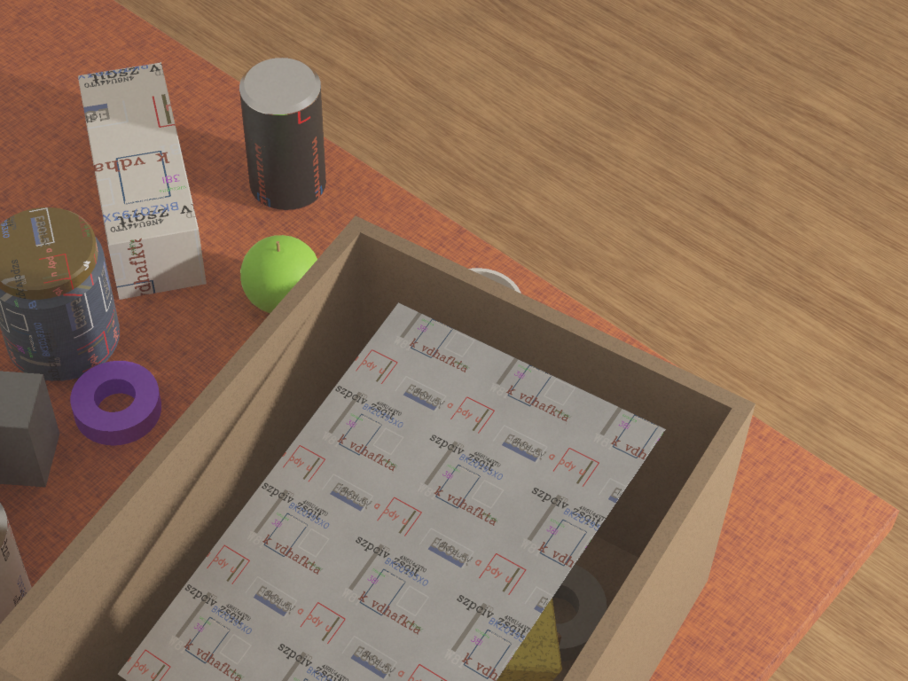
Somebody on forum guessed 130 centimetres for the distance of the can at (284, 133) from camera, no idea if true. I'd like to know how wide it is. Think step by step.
Depth ≈ 140.5 cm
Edges: (245, 136), (323, 131)
Size in pixels = √((323 - 245)² + (136 - 131)²) = 78 px
Focal length ≈ 1710 px
Real size = depth · size in pixels / focal length = 140.5 · 78 / 1710 = 6.4 cm
